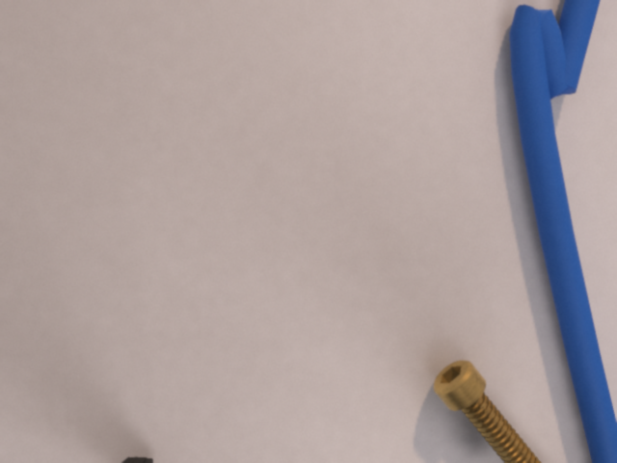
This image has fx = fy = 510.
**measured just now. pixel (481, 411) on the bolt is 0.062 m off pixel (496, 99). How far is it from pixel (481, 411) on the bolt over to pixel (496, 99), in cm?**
6.2 centimeters, going by the figure you gave.

